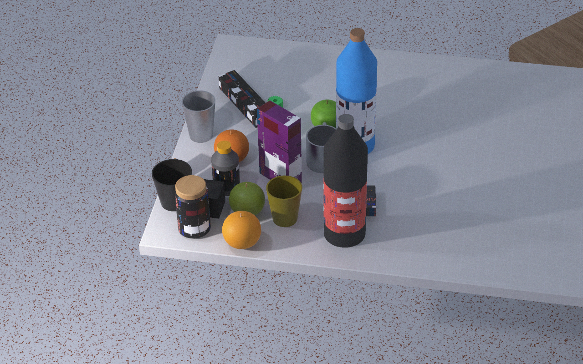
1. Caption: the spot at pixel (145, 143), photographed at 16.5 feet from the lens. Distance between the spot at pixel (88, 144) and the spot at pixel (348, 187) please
6.1 feet
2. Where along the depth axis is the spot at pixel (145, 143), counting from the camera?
16.5 feet
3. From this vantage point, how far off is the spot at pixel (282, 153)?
11.9 feet
